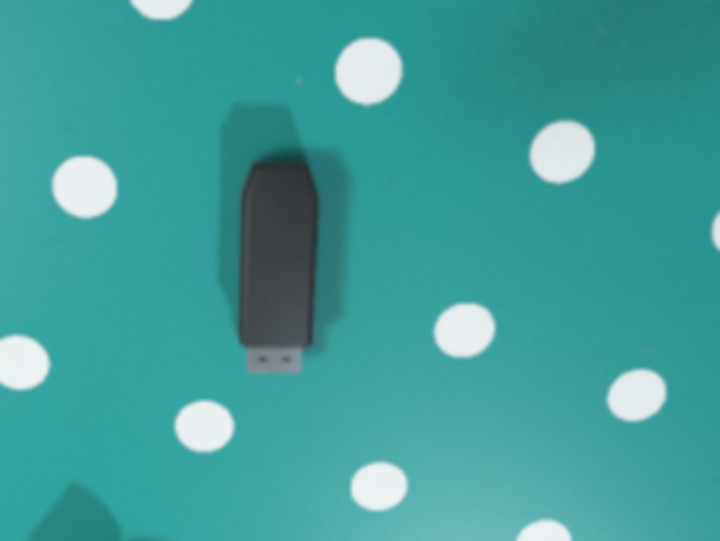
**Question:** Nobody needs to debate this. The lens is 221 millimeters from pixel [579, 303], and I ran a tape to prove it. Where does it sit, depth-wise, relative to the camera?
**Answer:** 221 millimeters

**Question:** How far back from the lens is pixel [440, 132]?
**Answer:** ~200 millimeters

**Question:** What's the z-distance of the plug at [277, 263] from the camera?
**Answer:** ~197 millimeters

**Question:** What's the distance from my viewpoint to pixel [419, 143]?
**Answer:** ~201 millimeters

